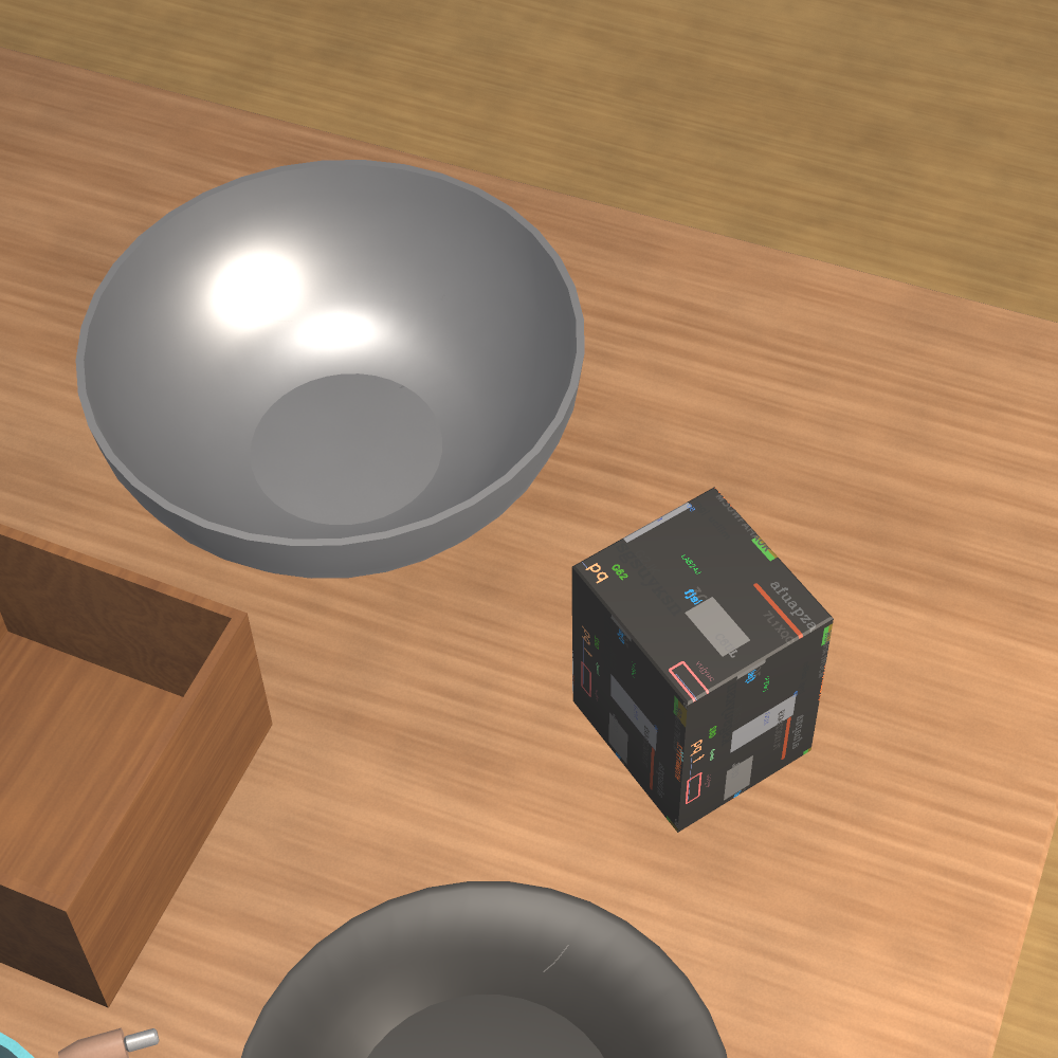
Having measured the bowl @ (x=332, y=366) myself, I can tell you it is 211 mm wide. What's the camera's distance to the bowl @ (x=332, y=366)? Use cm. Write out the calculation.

Real size = 21.1 cm (from the question)
Endpoints: (76, 369), (581, 369)
Apparent size = 581 − 76 = 505 px
Focal length ≈ 2140 px
Depth = focal length × real size ÷ apparent size = 2140 × 21.1 ÷ 505 = 89.4 cm
